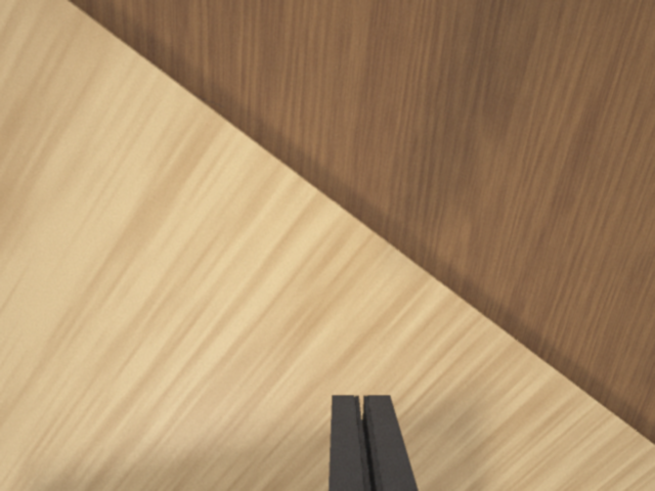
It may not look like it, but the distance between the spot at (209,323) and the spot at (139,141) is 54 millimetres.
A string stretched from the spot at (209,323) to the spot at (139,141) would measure 54 millimetres.
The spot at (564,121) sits 105 millimetres from the camera.
